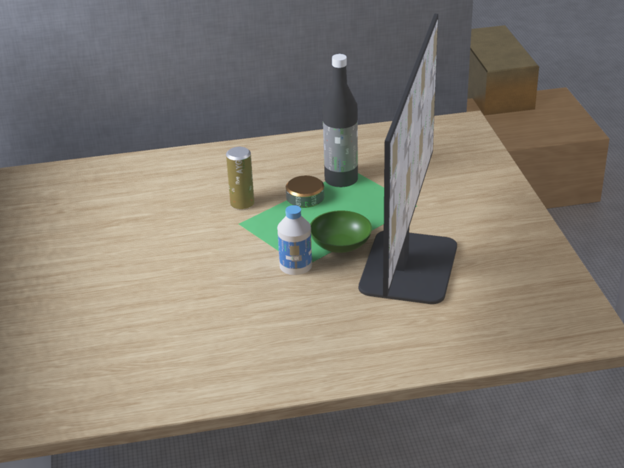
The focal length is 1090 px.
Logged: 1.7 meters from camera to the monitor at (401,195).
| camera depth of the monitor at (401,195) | 1.7 meters. |
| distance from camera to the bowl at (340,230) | 2 meters. |
